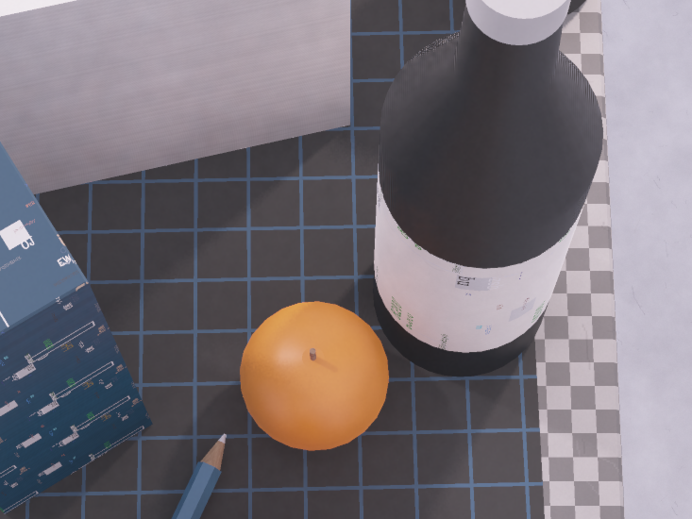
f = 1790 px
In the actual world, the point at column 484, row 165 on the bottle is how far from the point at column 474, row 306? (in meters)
0.111
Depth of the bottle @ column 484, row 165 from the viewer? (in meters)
0.575
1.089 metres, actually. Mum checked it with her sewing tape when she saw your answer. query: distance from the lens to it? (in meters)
1.089
